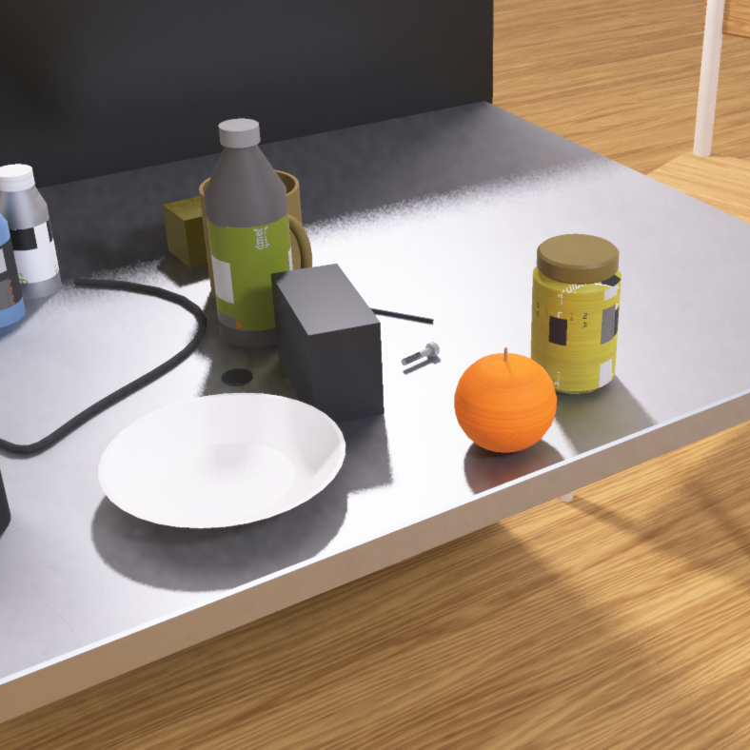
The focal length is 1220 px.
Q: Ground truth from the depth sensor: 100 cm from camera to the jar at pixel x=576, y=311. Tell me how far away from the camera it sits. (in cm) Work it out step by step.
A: Depth = 100.0 cm (given)
No estimate is needed, so the answer is 100.0 cm.
